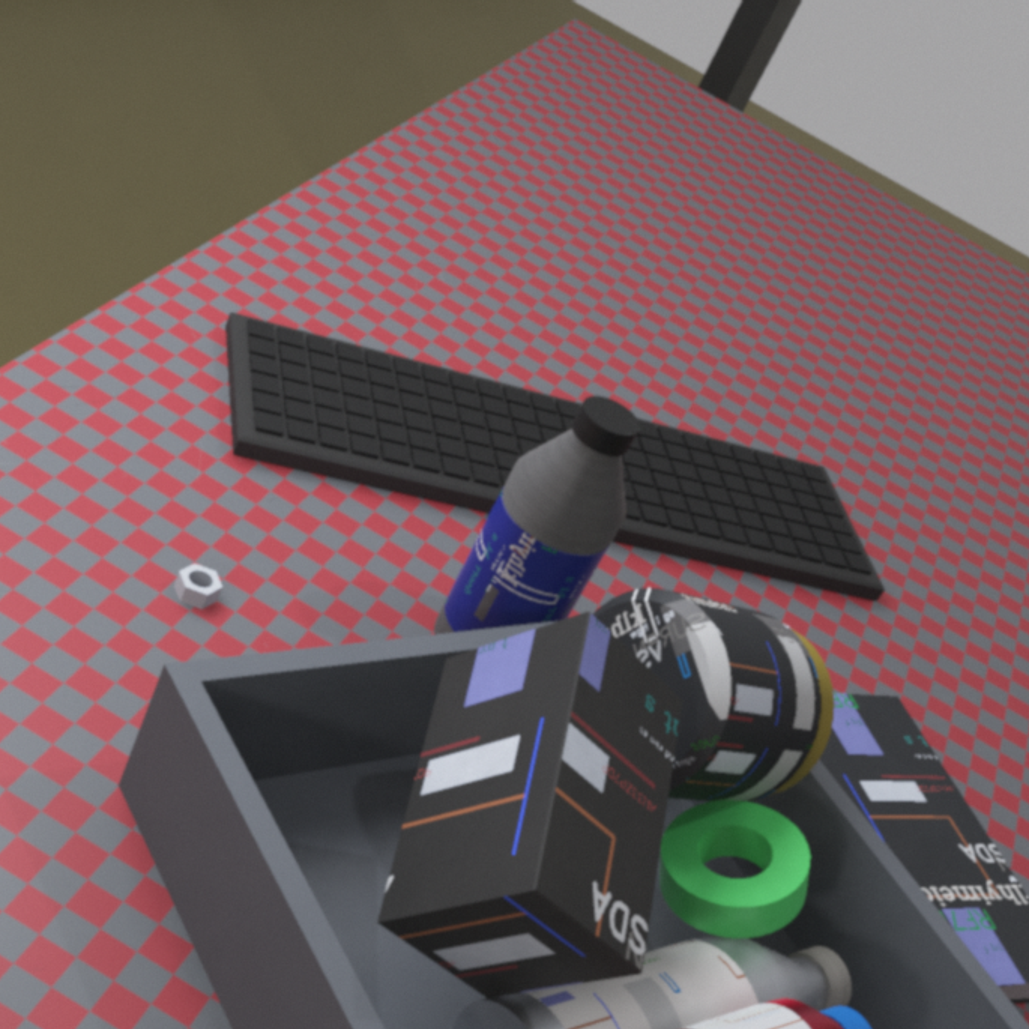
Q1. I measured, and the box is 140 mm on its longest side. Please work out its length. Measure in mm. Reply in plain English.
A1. It's 140 mm long.

